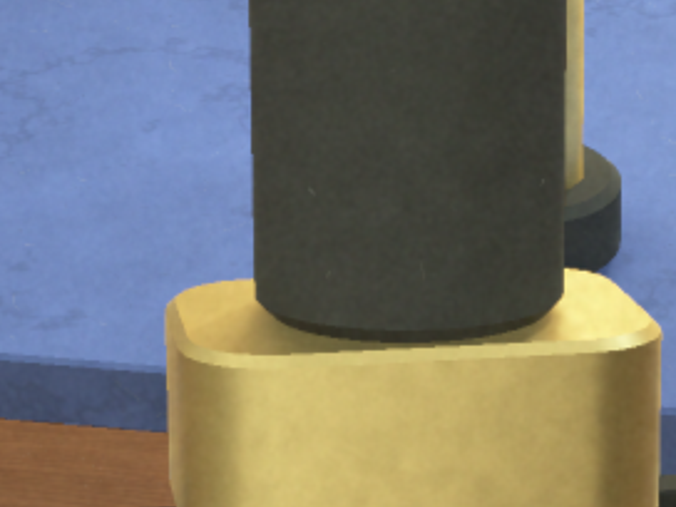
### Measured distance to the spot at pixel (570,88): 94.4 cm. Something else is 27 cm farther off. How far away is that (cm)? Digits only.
121.4

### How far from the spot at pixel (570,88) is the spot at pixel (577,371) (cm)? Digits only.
53.3

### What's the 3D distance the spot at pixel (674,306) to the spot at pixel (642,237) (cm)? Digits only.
5.7

